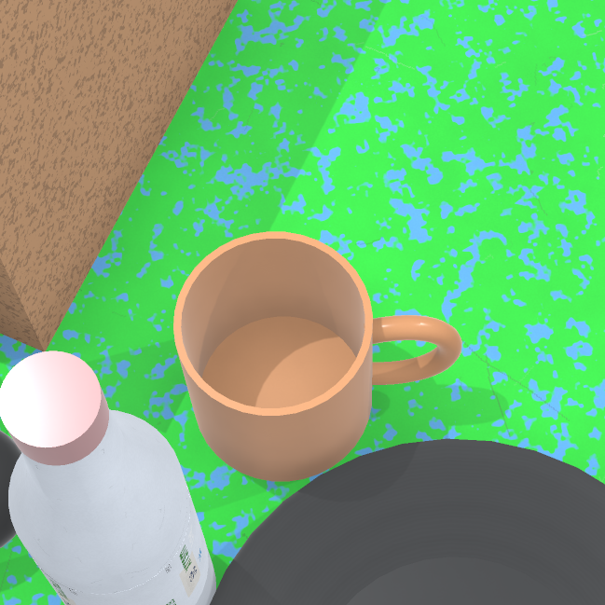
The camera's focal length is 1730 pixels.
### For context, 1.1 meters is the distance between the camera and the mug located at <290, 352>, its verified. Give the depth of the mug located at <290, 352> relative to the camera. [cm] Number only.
110

